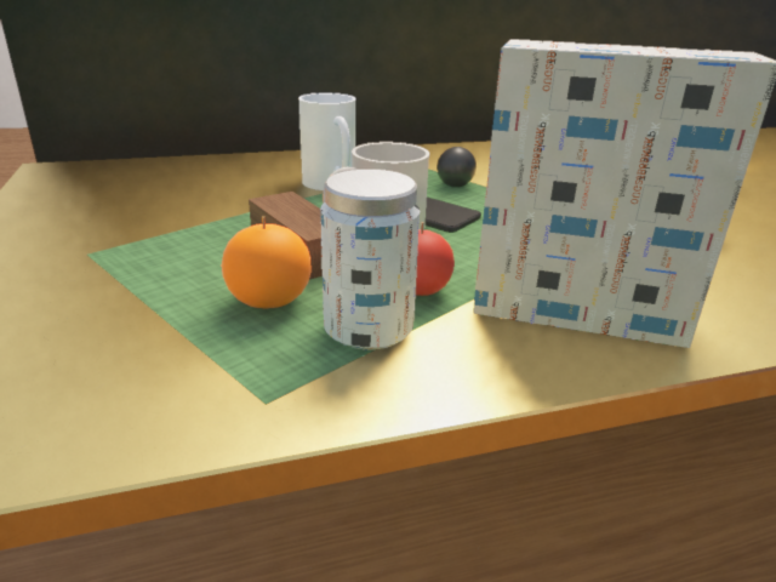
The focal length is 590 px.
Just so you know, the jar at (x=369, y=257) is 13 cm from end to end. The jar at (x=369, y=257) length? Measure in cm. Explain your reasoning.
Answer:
True size: about 13.0 cm (from the question)
So the length is 13.0 cm.
